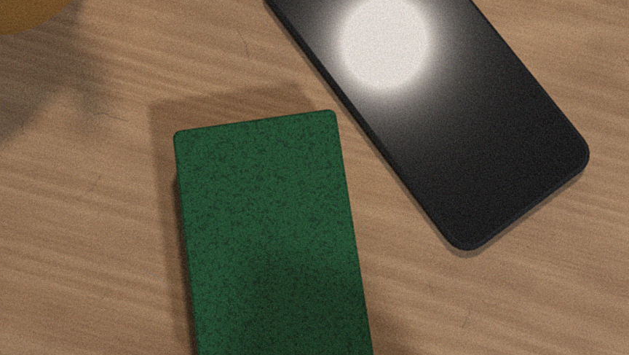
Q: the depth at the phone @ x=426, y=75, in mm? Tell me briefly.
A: 375 mm from the camera.
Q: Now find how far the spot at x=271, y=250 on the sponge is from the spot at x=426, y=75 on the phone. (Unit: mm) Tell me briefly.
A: 101 mm
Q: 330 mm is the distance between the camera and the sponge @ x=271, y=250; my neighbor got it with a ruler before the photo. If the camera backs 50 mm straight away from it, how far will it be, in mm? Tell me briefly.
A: Going by the figure you gave, it's 380 mm.
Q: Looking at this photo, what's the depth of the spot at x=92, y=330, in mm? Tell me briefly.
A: 356 mm from the camera.
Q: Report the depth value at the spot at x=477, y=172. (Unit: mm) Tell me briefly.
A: Depth: 359 mm.
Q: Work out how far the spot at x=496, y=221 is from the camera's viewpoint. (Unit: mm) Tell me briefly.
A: That's 355 mm.
